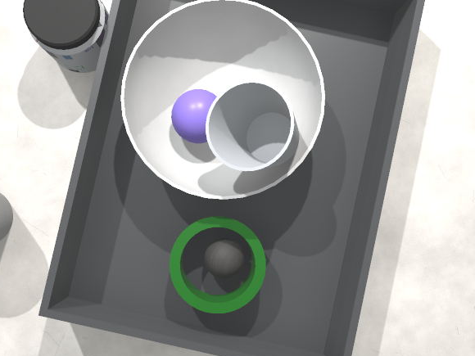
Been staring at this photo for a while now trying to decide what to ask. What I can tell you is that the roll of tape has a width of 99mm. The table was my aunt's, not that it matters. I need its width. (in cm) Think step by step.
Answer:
Real size ≈ 9.9 cm (from the question)
So the width is 9.9 cm.
